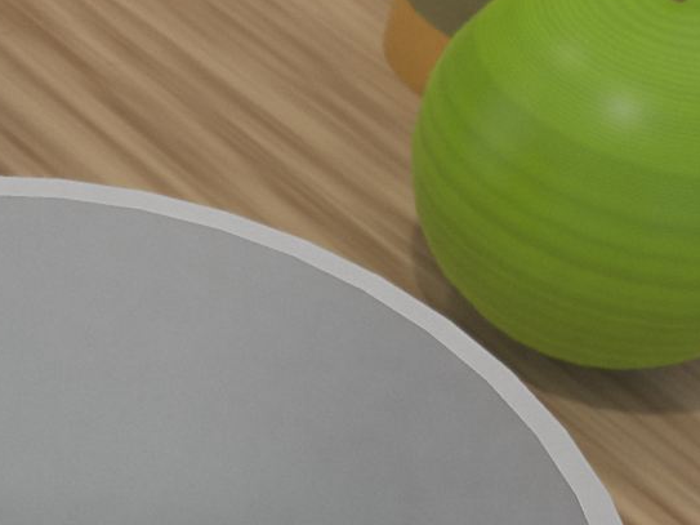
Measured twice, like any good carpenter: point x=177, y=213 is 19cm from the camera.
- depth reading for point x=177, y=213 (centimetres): 19
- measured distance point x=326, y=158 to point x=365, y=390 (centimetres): 18
